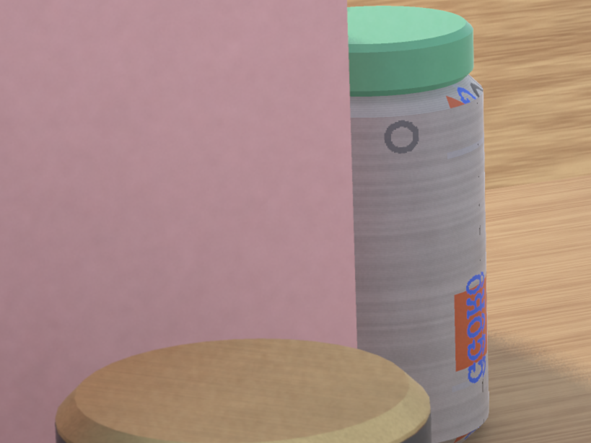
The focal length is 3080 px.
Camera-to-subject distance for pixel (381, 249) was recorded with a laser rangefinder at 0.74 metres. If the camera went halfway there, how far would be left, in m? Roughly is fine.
0.37 metres
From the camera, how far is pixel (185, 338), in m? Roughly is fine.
roughly 0.6 metres
